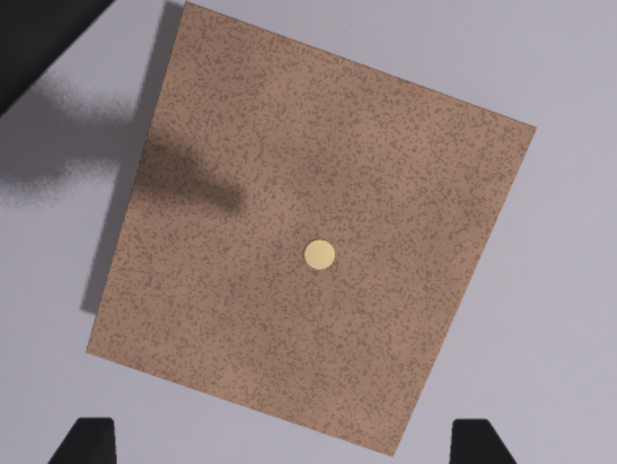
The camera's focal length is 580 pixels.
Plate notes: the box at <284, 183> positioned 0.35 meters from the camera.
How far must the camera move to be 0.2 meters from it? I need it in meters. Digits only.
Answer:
0.15
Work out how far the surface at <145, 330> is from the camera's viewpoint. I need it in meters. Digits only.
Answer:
0.369
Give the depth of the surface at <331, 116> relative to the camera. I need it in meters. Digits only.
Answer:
0.342
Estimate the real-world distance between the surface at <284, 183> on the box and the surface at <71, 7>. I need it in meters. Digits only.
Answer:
0.182
